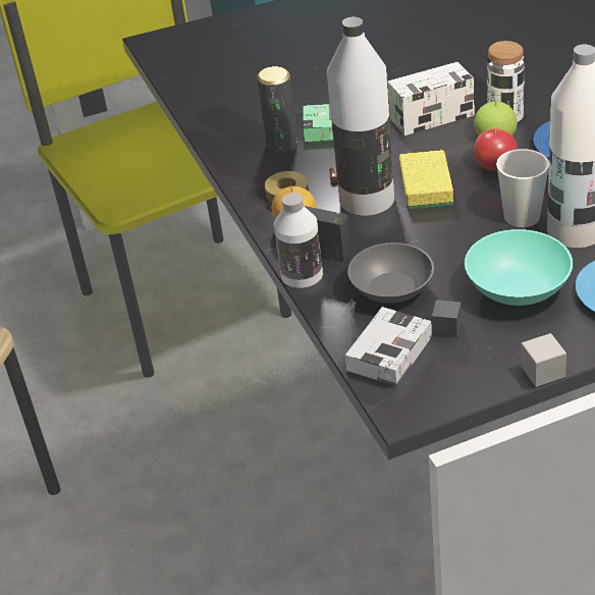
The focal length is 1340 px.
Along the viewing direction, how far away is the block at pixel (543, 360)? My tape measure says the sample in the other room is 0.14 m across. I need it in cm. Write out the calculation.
True span ~ 6.4 cm
Edges: (522, 367), (565, 352)
Span in the image = sqrt((565 - 522)**2 + (367 - 352)**2) = 46 px
Depth = focal length * true span / span in the image = 1340 * 6.4 / 46 = 186.4 cm
